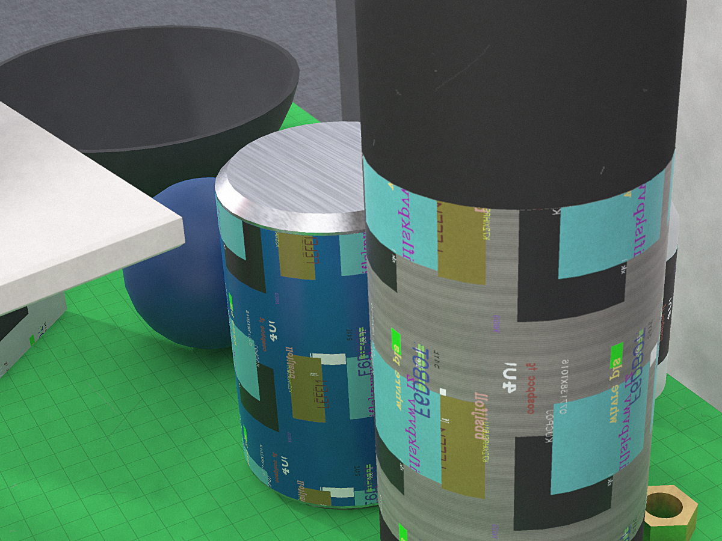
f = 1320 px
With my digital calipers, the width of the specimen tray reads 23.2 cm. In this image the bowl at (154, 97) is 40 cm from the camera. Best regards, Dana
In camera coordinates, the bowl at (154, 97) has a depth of 40 cm.
